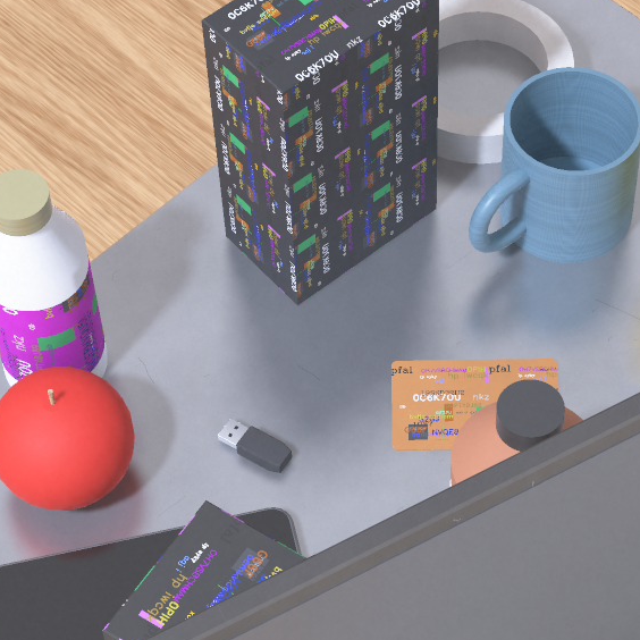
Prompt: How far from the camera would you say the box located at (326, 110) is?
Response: 1103 millimetres.

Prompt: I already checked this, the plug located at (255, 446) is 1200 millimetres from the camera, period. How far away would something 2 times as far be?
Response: 2400 millimetres.

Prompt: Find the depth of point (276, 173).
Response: 1176 millimetres.

